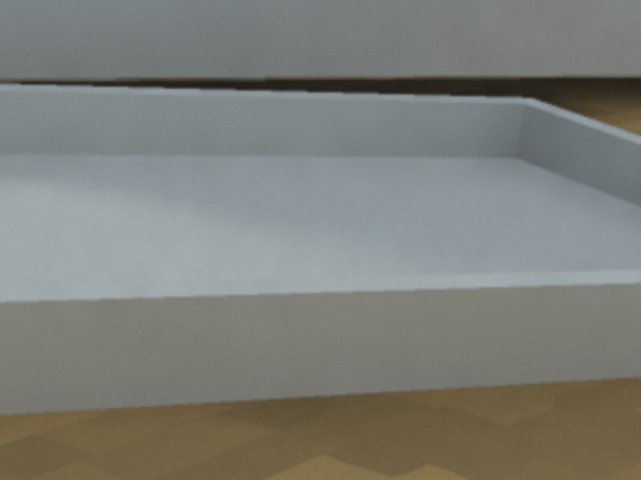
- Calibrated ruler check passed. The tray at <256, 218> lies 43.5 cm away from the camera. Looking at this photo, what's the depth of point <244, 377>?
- The camera is 32.4 cm from point <244, 377>.
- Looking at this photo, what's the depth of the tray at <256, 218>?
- No need to estimate: it's 43.5 cm.
